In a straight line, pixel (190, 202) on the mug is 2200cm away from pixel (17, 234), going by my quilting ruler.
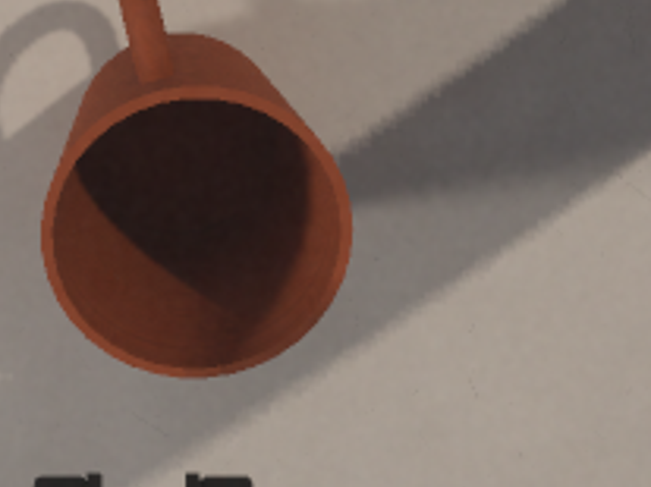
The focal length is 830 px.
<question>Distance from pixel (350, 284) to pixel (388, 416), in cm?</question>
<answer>roughly 6.6cm</answer>
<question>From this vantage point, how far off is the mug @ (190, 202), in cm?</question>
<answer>roughly 32.3cm</answer>
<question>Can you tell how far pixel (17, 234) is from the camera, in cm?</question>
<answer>roughly 31.6cm</answer>
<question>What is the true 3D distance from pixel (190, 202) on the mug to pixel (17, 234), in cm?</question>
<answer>I think there's been a mix-up: it looks like 7.1cm, not 2200cm.</answer>
